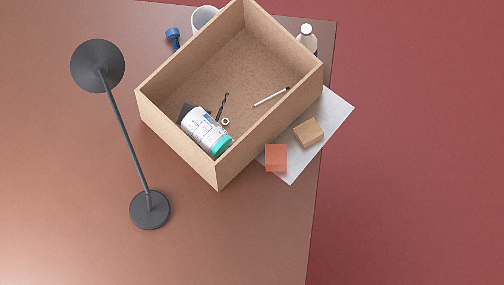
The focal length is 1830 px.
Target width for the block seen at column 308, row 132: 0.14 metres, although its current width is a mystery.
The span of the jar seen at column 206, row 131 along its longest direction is 0.13 metres.
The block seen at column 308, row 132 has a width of 0.07 metres.
